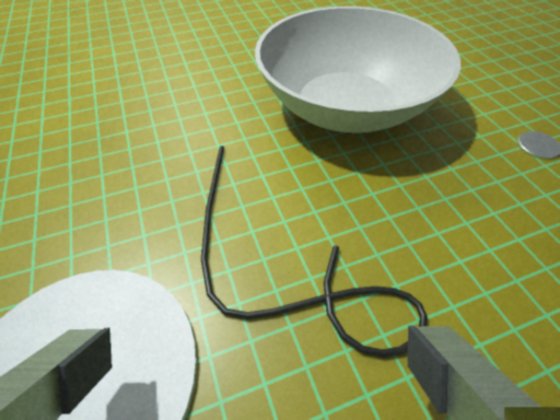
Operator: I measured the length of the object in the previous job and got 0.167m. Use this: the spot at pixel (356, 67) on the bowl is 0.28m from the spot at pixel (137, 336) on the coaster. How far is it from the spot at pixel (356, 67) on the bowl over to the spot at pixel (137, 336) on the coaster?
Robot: 0.28m
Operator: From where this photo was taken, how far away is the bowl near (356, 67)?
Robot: 0.322m
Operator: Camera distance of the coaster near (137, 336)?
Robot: 0.178m
